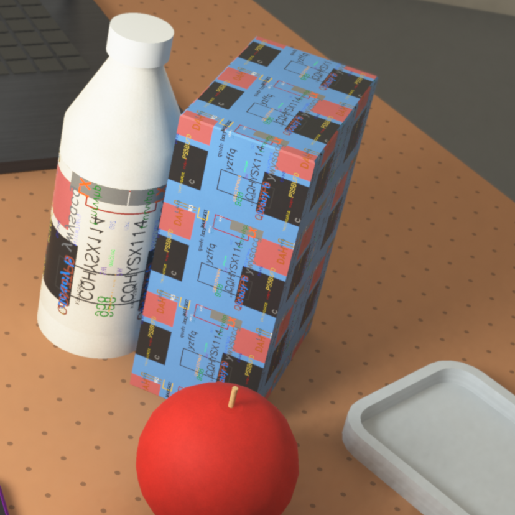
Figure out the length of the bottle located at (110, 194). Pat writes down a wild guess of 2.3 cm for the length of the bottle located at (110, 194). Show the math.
Distance from the camera ≈ 72.4 cm
Edge pixels: (77, 354), (142, 13)
Span in the image = √((142 − 77)² + (354 − 13)²) = 347 px
Focal length ≈ 1470 px
Physical span = distance from the camera × span in the image ÷ focal length = 72.4 × 347 ÷ 1470 = 17.1 cm
